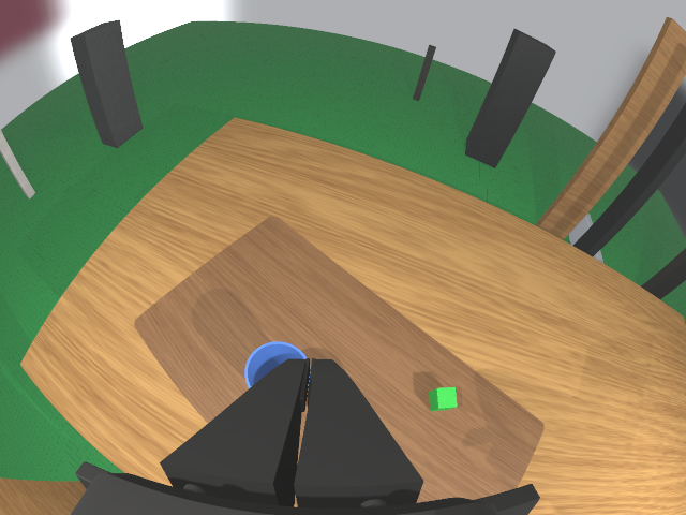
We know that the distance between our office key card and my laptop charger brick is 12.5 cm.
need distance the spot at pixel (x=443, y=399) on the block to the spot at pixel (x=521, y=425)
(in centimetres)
16.7
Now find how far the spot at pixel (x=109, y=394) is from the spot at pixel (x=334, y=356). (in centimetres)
34.5
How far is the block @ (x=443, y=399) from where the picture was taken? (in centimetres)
36.7
